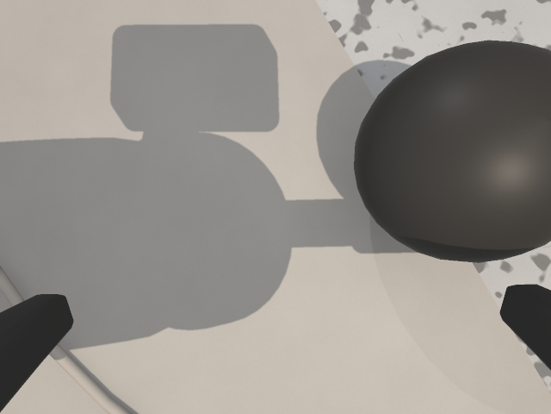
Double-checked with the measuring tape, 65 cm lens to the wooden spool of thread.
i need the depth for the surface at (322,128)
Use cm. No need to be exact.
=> 13 cm
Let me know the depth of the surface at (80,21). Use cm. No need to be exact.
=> 14 cm
